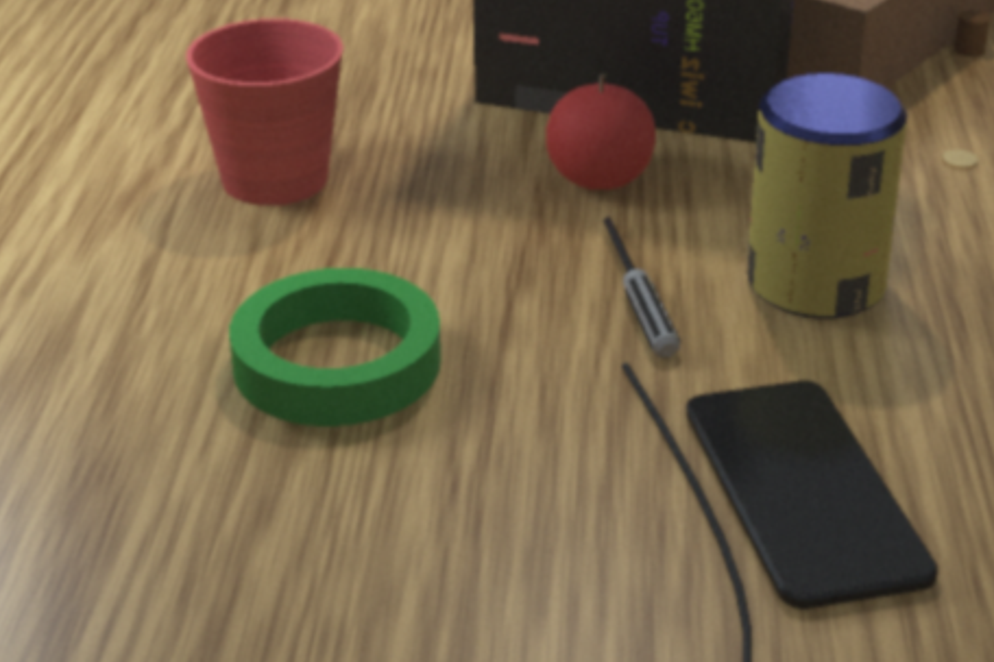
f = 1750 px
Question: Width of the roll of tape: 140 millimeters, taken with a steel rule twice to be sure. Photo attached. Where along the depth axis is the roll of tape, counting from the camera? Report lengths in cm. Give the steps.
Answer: True size = 14.0 cm (from the question)
Opposite edges: (232, 347), (439, 347)
Size in the image = 439 - 232 = 207 px
Depth = focal length × true size / size in the image = 1750 × 14.0 / 207 = 118.4 cm
